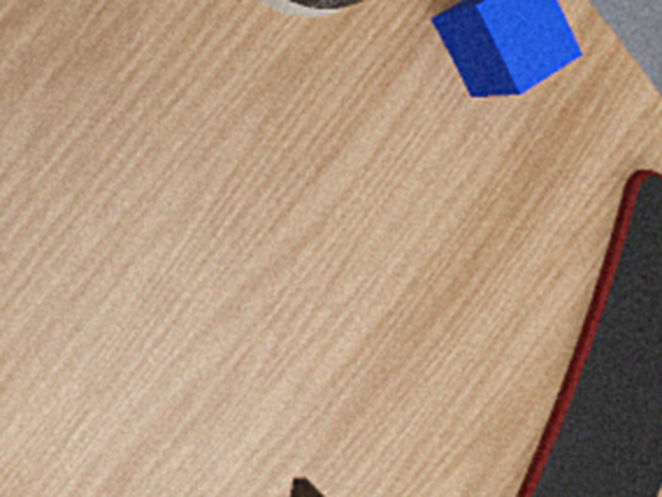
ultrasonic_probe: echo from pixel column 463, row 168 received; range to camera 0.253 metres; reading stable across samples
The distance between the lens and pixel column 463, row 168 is 0.253 metres.
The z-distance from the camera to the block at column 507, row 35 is 0.22 metres.
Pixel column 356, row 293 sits 0.245 metres from the camera.
